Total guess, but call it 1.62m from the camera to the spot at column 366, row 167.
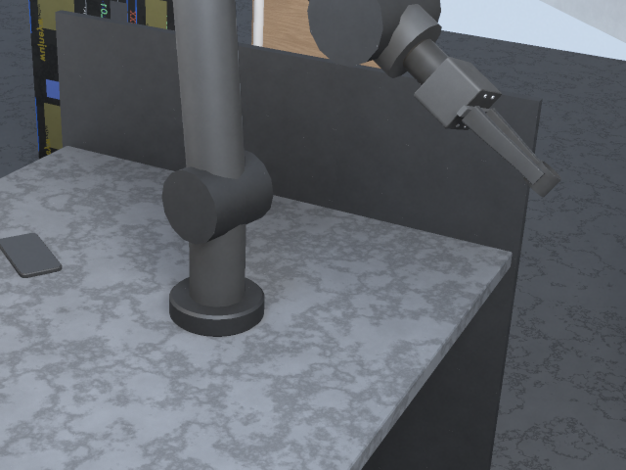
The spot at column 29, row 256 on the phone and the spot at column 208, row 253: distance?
0.38m
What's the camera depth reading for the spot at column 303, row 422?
1.42m
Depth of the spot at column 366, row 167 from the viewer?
1.97m
